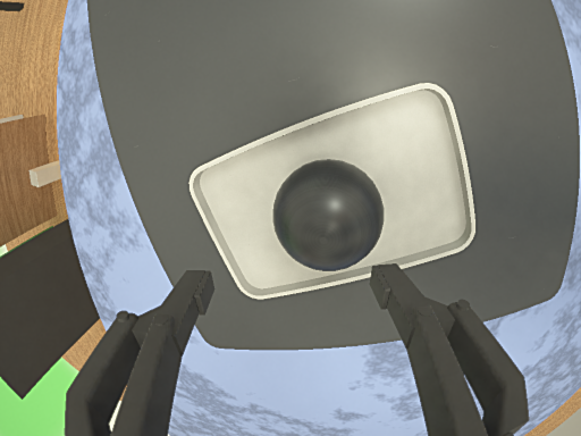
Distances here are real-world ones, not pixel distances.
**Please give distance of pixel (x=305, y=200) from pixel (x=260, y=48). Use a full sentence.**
The direct distance between pixel (x=305, y=200) and pixel (x=260, y=48) works out to 11.9 centimetres.

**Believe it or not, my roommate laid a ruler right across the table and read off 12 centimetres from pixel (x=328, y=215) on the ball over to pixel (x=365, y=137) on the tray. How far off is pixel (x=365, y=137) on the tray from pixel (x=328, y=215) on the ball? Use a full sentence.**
The Euclidean distance from pixel (x=328, y=215) on the ball to pixel (x=365, y=137) on the tray measures 12 centimetres.

